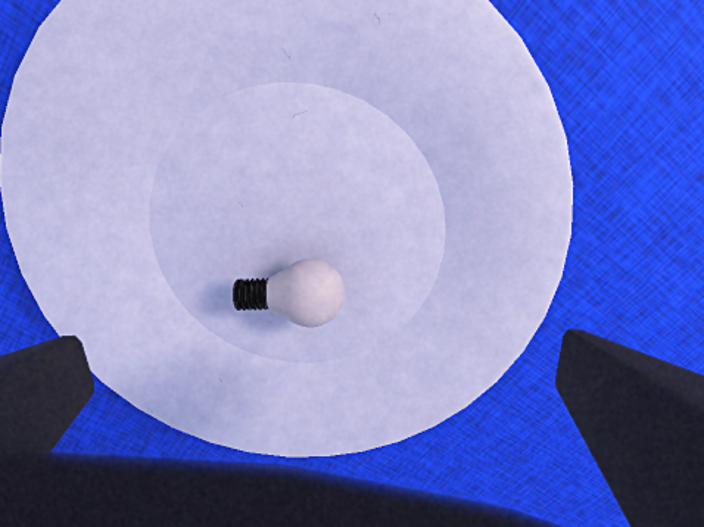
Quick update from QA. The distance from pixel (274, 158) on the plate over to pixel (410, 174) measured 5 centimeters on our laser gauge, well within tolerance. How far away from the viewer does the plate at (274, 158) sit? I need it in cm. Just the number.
15
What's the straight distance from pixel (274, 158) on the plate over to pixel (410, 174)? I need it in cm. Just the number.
5
